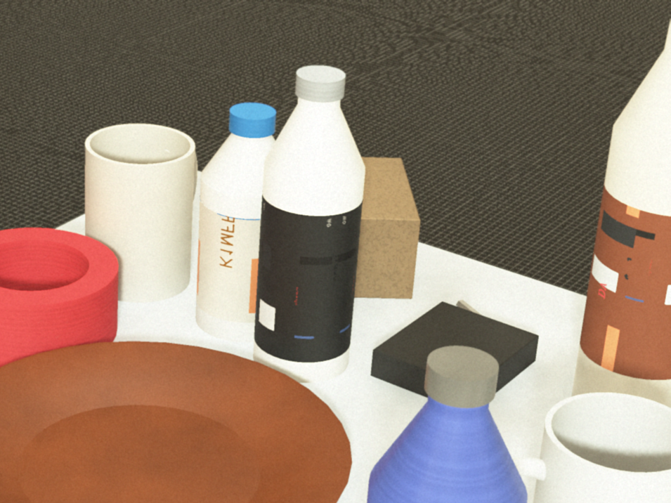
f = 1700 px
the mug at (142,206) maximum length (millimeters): 128
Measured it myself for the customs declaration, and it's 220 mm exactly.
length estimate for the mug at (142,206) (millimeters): 220
